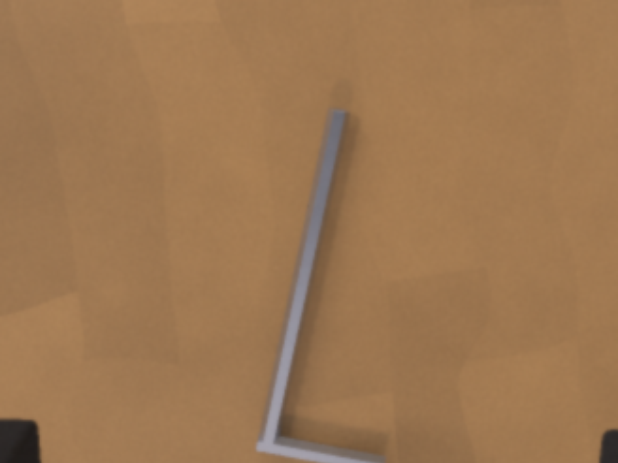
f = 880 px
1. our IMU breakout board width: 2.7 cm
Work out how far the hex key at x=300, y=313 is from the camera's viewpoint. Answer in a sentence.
The hex key at x=300, y=313 sits 15.7 cm from the camera.
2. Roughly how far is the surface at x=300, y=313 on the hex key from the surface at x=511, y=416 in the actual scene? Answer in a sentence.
The direct distance between the surface at x=300, y=313 on the hex key and the surface at x=511, y=416 works out to 4.5 cm.
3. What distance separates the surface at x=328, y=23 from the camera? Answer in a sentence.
Seen from the camera, the surface at x=328, y=23 lies at a depth of 14.7 cm.
